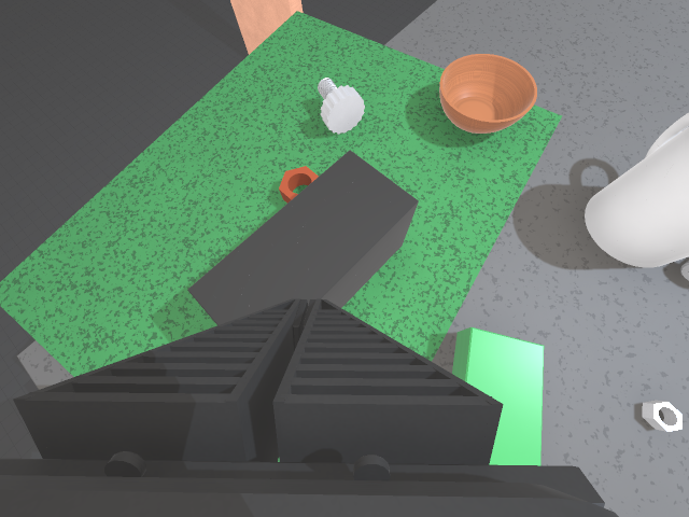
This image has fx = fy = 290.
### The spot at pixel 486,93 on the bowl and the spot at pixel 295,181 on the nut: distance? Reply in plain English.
A straight line from the spot at pixel 486,93 on the bowl to the spot at pixel 295,181 on the nut would be 254 mm long.

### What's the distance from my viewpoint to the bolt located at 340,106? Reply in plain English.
In camera coordinates, the bolt located at 340,106 has a depth of 308 mm.

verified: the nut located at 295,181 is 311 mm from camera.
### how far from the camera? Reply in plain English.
The camera sees the nut located at 295,181 at a depth of 311 mm.

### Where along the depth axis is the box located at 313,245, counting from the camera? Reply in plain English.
The distance from the camera to the box located at 313,245 is 203 mm.

